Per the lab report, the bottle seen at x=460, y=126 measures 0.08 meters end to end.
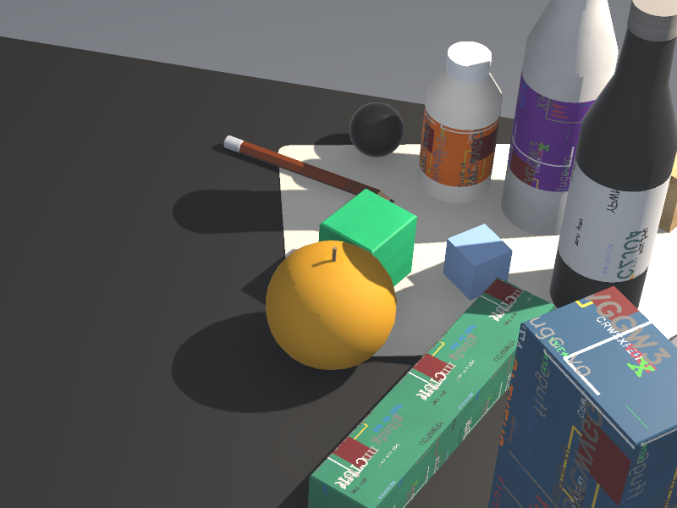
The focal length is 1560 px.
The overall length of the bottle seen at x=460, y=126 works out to 0.08 meters.
